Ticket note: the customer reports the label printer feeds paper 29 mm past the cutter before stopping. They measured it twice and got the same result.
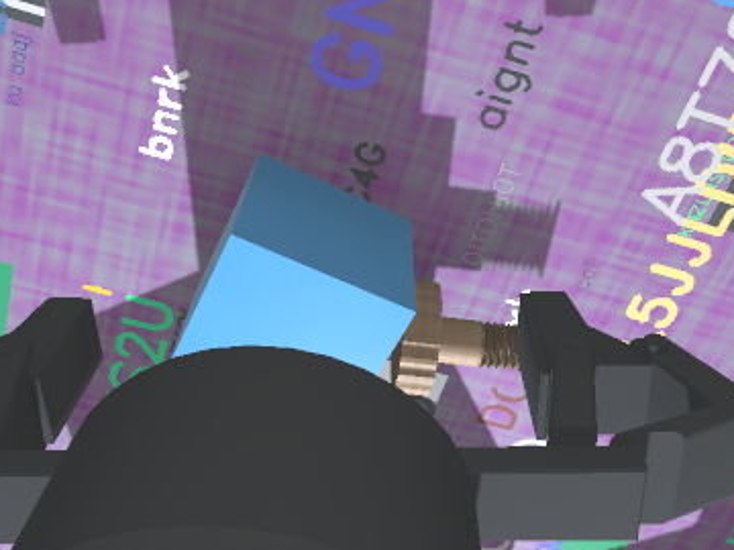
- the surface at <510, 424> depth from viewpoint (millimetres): 238
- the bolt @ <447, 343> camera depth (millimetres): 198
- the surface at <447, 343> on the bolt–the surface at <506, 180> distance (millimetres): 43
